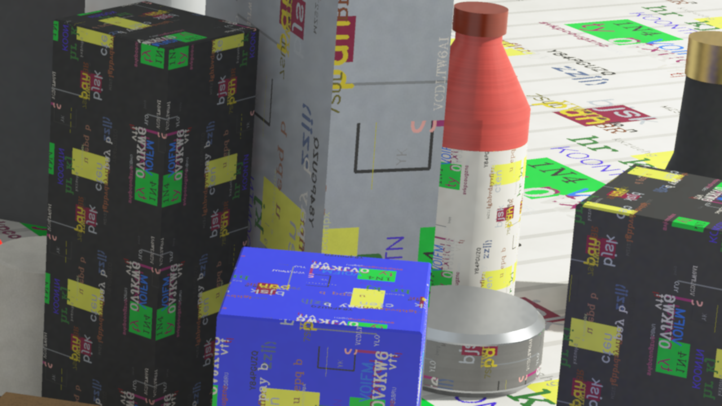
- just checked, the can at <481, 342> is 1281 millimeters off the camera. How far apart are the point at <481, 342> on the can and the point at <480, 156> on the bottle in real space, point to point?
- 119 millimeters.
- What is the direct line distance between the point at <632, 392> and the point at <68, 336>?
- 339 millimeters.
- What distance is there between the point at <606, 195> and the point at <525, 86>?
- 983 millimeters.
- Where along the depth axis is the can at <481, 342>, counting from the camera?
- 1281 millimeters.
